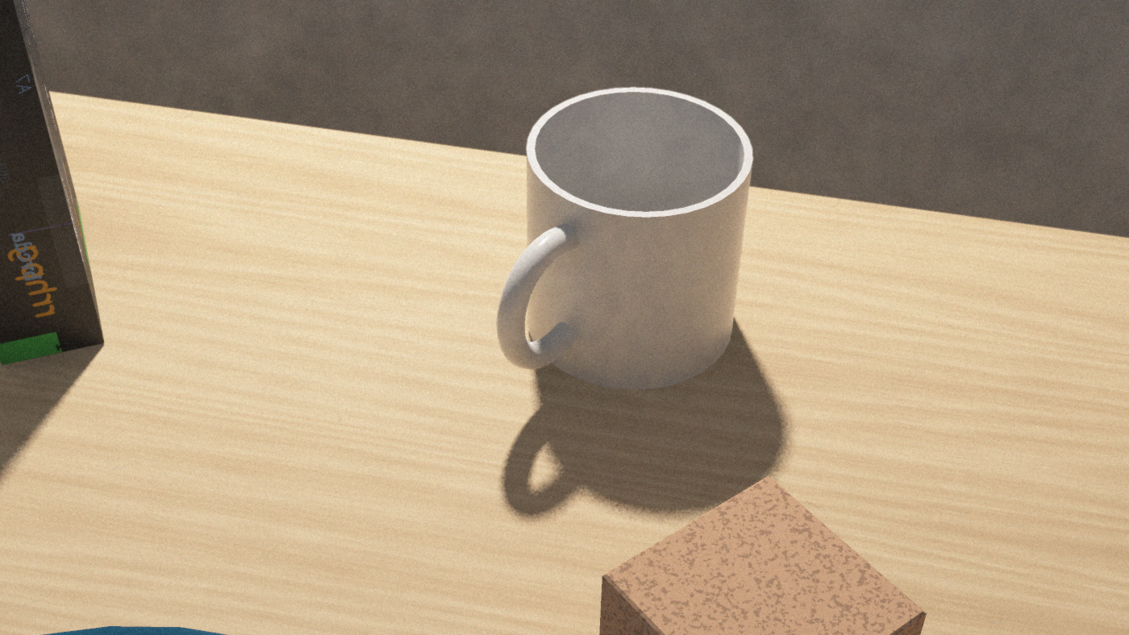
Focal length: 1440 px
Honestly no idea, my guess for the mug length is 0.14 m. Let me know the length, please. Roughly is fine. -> 0.12 m
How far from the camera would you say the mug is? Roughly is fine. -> 0.51 m
